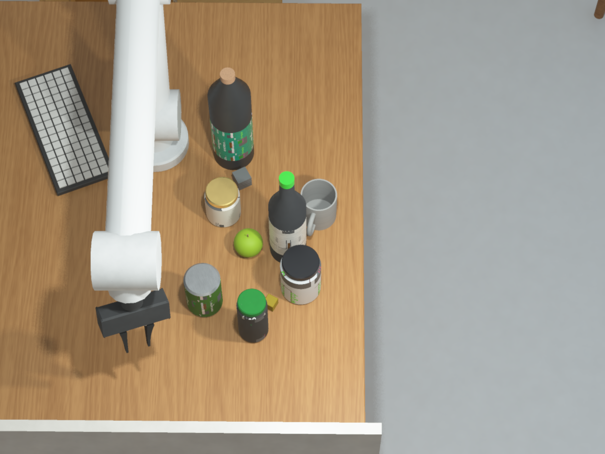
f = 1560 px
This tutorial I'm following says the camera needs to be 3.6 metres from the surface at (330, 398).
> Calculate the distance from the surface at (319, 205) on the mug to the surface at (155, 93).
A string stretched from the surface at (319, 205) on the mug to the surface at (155, 93) would measure 0.53 metres.
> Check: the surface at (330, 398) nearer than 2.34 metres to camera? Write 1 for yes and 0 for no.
0
